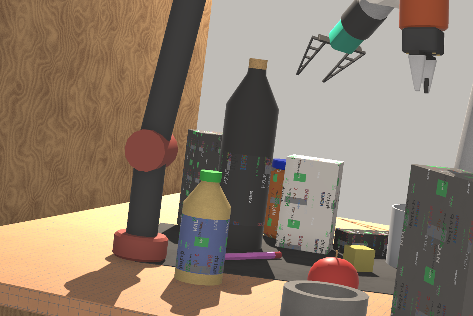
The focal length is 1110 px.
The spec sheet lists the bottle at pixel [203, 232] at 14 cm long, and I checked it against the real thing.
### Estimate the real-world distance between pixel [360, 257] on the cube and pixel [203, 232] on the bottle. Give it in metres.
0.32 meters

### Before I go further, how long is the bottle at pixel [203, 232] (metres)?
0.14 meters

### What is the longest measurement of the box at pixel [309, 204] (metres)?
0.14 meters

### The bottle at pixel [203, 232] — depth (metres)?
1.35 meters

